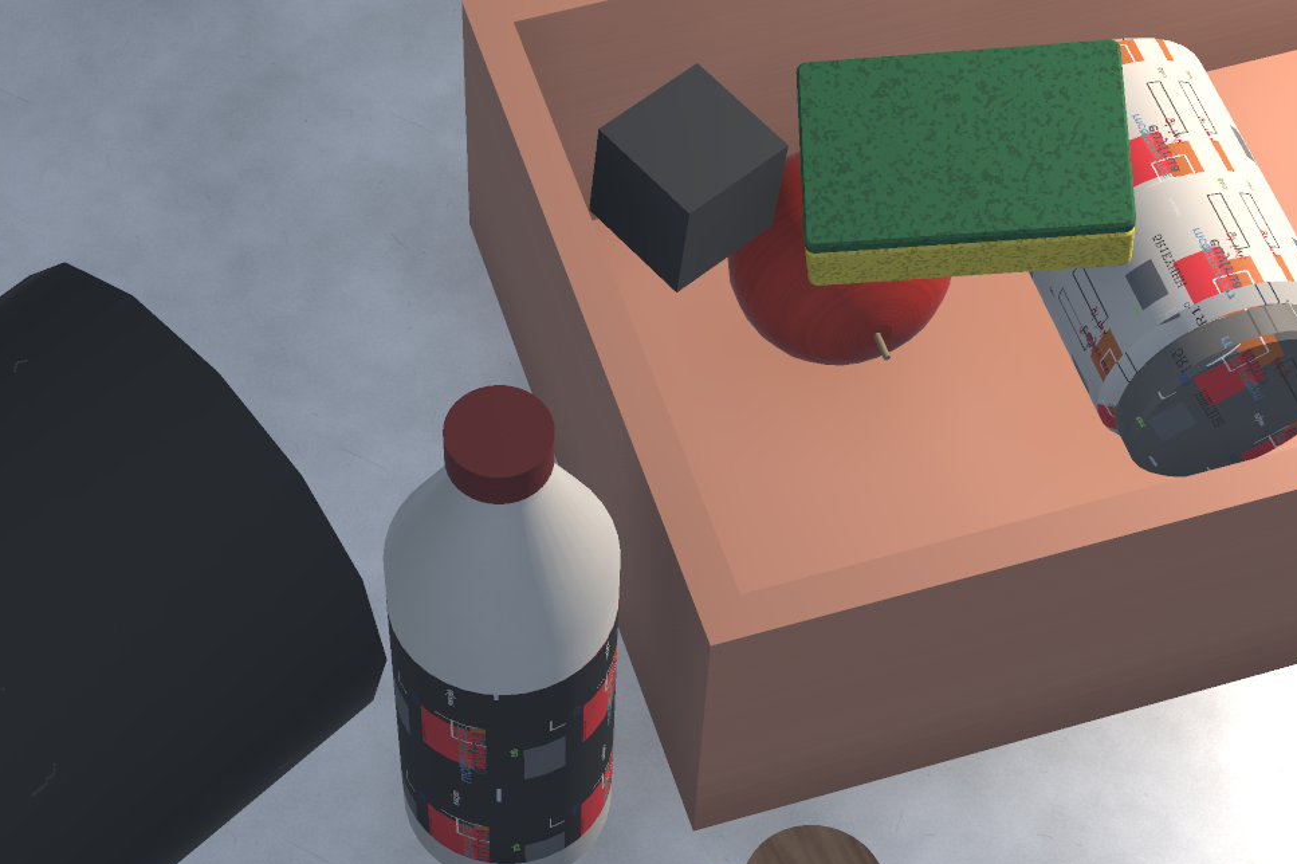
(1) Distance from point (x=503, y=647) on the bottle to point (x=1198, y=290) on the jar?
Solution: 0.29 m
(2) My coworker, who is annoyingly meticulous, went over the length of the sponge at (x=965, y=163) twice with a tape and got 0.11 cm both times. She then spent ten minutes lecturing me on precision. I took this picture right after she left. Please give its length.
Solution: It looks closer to 0.11 m, so I'd double-check that 0.11 cm.
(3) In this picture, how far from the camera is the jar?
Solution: 0.97 m
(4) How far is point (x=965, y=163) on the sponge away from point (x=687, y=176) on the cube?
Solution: 0.09 m
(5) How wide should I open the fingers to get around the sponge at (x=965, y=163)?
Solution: 0.07 m
